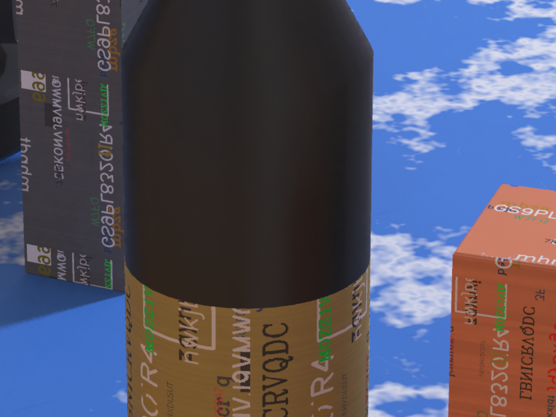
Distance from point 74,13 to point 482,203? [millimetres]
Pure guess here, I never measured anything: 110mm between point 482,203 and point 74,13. 254 mm
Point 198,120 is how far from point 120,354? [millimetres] 354 mm
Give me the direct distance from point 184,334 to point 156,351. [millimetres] 17 mm
